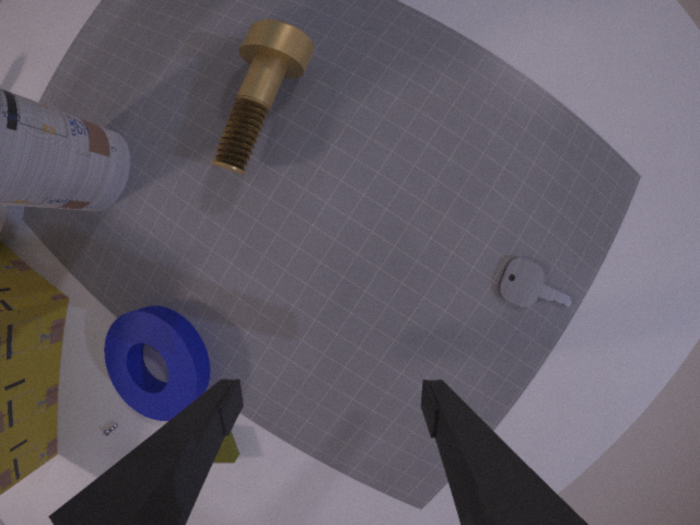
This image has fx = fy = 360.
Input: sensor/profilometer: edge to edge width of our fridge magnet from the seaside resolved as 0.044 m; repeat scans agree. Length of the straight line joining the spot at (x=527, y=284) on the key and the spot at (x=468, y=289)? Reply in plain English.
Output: Measured point to point, the spot at (x=527, y=284) on the key and the spot at (x=468, y=289) are 0.035 m apart.
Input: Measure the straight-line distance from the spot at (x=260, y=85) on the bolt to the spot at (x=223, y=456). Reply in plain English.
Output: A straight line from the spot at (x=260, y=85) on the bolt to the spot at (x=223, y=456) would be 0.215 m long.
